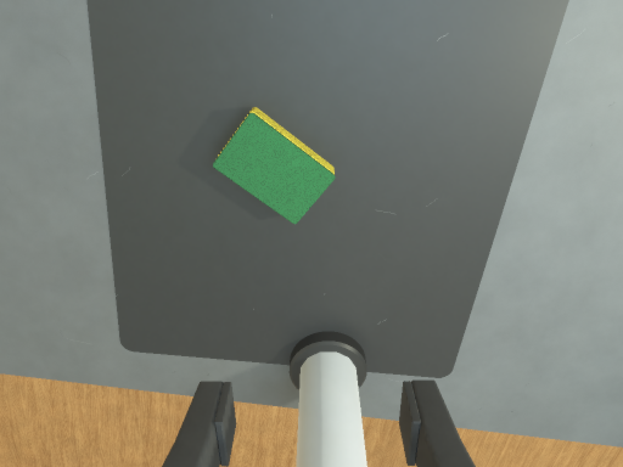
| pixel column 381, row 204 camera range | 0.467 metres |
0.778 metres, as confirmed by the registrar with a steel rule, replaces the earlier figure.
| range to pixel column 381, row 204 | 0.778 metres |
